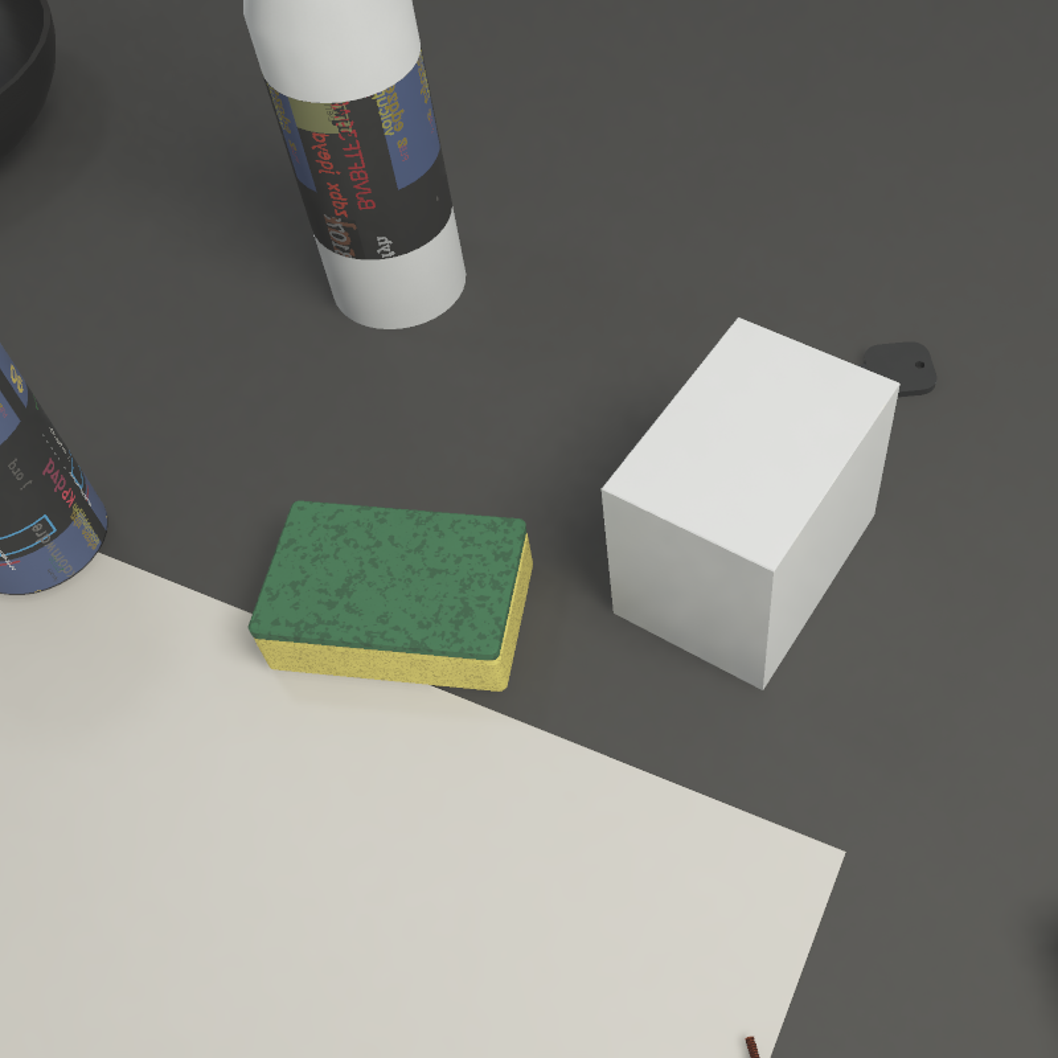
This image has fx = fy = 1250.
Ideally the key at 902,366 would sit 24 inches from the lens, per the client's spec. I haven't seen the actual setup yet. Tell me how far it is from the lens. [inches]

roughly 20.5 inches

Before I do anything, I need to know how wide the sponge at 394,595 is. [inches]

roughly 2.4 inches

